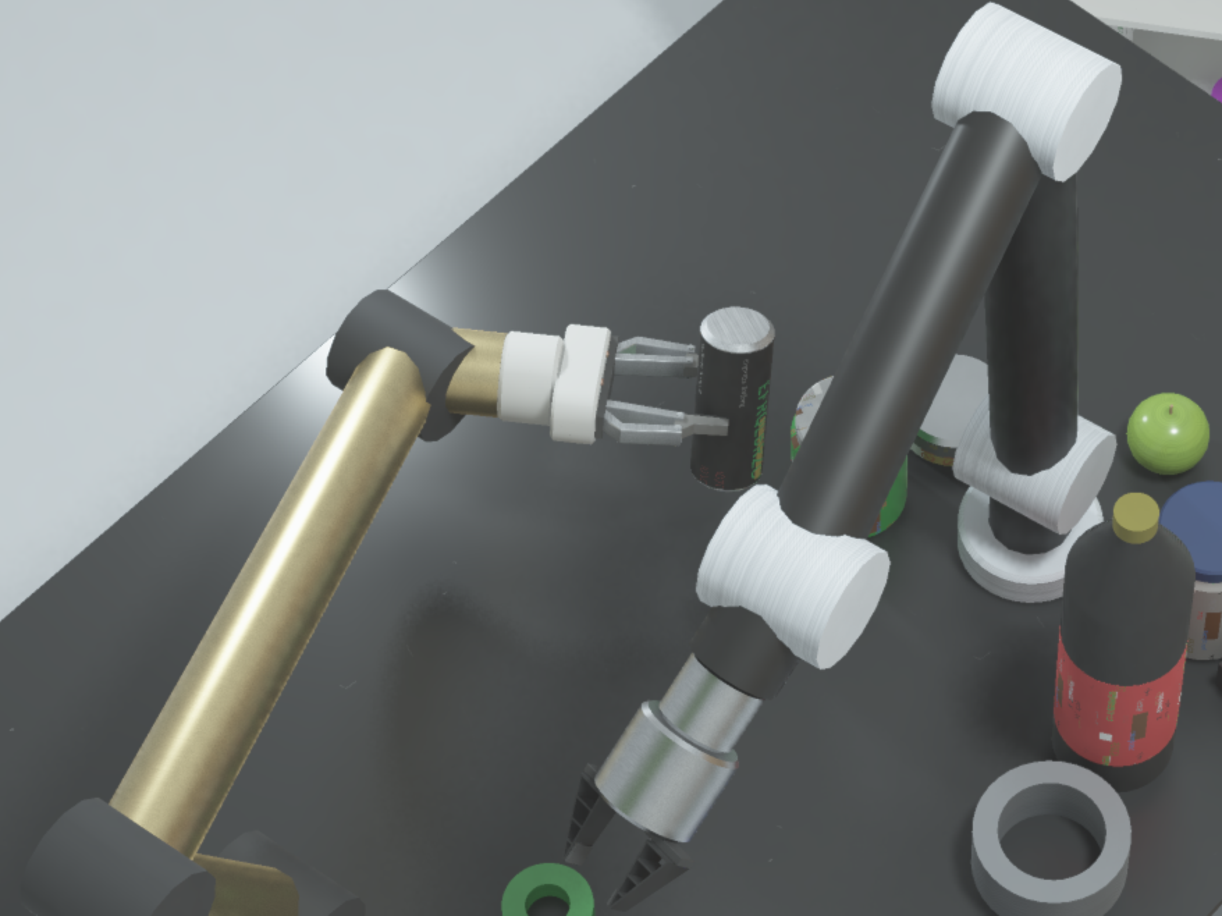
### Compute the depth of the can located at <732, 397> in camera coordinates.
Approximately 2.95 m

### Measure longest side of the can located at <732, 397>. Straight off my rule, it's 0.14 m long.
0.14 m

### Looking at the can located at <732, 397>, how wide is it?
Approximately 0.05 m

